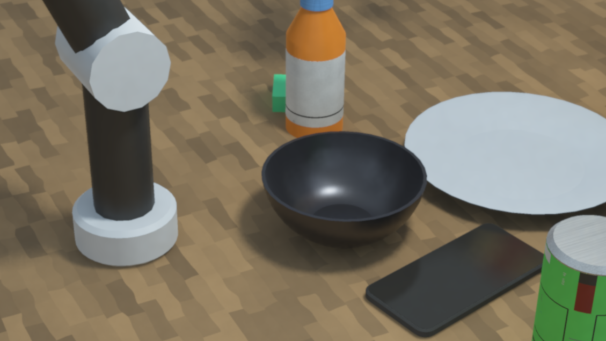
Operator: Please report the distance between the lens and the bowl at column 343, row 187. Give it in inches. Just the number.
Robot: 42.5
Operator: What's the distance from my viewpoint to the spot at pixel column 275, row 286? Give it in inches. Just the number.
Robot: 38.5
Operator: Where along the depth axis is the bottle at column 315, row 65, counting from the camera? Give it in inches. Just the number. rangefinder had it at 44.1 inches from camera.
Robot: 44.1
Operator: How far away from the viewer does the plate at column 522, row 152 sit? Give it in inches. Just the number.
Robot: 45
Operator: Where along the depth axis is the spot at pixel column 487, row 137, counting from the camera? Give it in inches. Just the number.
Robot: 45.9
